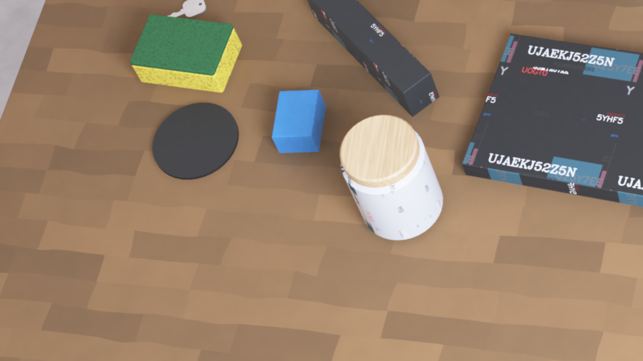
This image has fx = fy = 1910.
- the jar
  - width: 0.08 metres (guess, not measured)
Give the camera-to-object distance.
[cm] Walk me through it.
Physical span ≈ 8.3 cm
Edges: (352, 192), (429, 161)
Apparent span = √((429 − 352)² + (192 − 161)²) = 83 px
Depth = focal length × physical span / apparent span = 1910 × 8.3 / 83 = 191.0 cm
